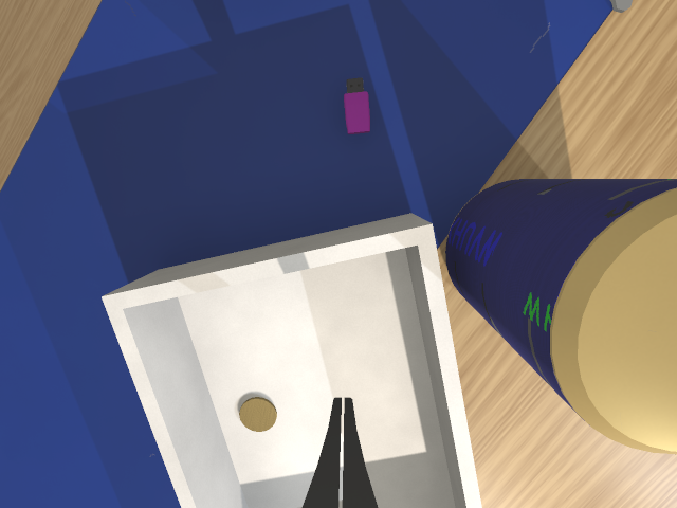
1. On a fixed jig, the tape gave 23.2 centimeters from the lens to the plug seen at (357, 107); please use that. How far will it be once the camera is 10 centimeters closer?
13.2 centimeters.
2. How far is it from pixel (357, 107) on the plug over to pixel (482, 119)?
Approximately 8.6 centimeters.
